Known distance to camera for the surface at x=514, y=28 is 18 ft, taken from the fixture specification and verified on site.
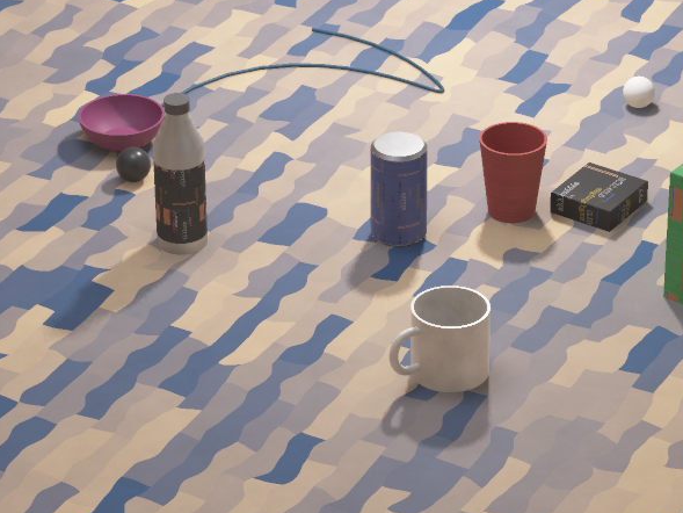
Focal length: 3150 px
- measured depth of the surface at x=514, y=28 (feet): 18
